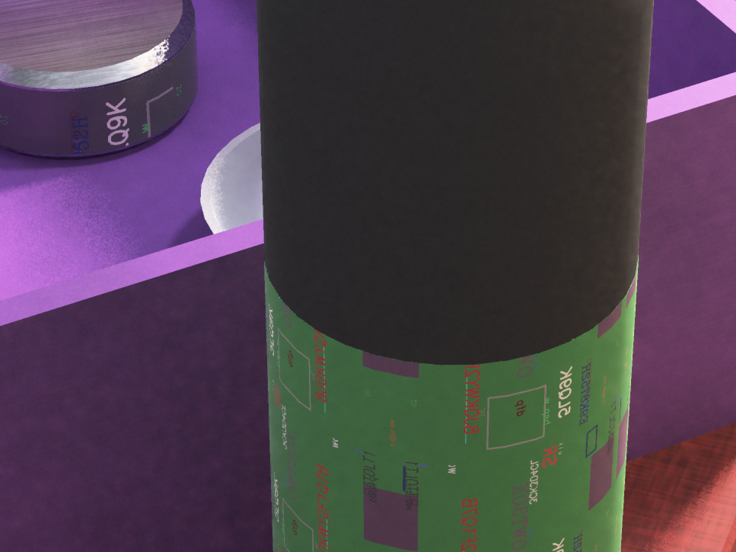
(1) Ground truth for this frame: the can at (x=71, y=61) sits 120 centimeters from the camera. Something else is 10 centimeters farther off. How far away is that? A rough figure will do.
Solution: 130 centimeters.
